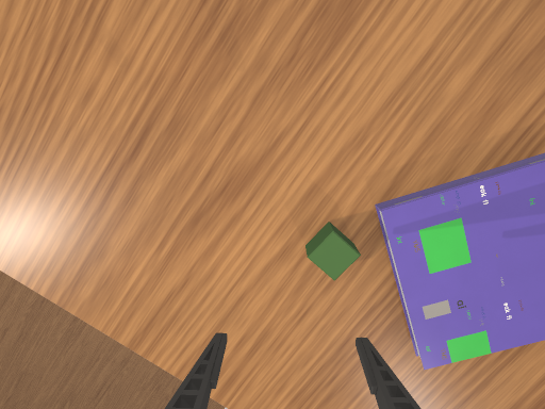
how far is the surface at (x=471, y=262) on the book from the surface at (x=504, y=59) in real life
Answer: Going straight from the surface at (x=471, y=262) on the book to the surface at (x=504, y=59) covers 5.9 inches.
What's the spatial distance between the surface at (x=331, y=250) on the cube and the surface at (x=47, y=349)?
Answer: Going straight from the surface at (x=331, y=250) on the cube to the surface at (x=47, y=349) covers 54.6 inches.
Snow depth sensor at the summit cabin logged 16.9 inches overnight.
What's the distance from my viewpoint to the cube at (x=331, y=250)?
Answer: The scene depth at the cube at (x=331, y=250) is 9.7 inches.
